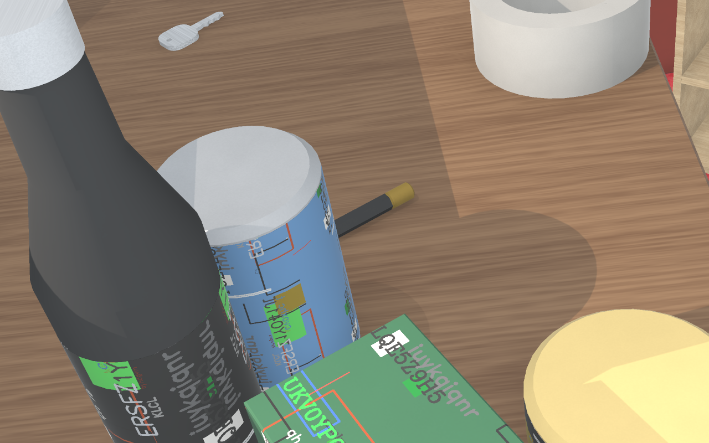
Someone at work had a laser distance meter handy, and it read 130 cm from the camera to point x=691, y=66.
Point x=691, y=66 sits 130 cm from the camera.
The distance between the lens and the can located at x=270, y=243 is 28 cm.
